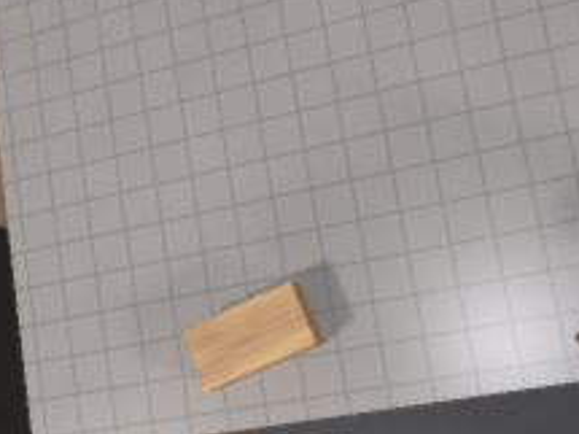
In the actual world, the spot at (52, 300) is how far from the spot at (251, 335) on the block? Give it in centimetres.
Close to 10.8 centimeters.
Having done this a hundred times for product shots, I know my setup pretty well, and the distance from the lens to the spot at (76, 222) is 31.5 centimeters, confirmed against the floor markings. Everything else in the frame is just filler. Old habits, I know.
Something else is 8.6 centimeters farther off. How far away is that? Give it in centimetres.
That would be 40.1 centimeters.
